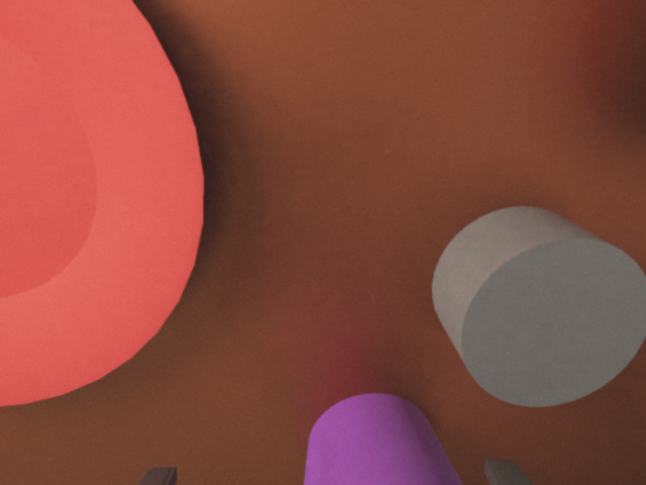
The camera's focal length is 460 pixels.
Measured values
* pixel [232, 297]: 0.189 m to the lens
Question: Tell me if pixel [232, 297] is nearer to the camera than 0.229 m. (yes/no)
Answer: Yes.

